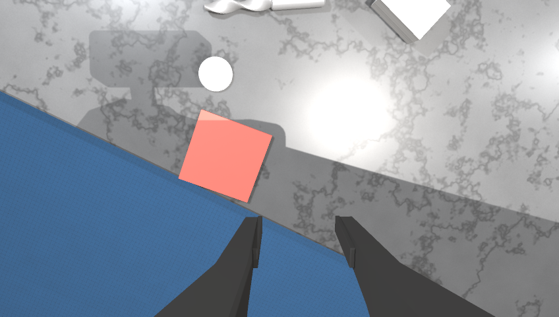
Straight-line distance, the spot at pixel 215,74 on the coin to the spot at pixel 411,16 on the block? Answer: That's roughly 141mm.
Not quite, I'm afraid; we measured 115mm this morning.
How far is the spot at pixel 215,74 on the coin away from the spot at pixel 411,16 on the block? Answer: I'll go with the given 115mm.
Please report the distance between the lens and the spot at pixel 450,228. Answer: 222mm from the camera.
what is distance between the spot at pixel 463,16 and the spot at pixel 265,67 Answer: It comes to 122mm.
